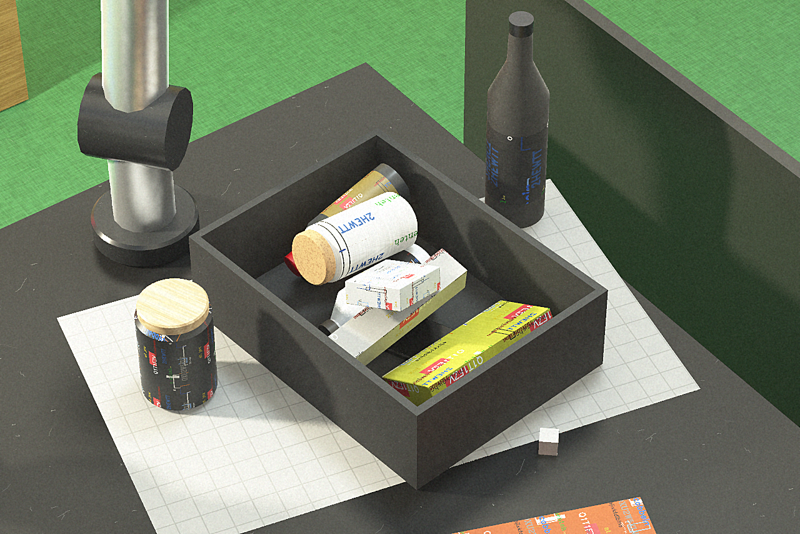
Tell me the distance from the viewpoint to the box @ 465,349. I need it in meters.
2.91

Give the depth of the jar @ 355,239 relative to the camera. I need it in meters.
2.93

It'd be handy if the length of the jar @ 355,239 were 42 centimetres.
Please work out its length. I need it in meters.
0.15

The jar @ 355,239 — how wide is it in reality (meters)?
0.07

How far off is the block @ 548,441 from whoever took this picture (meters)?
2.87

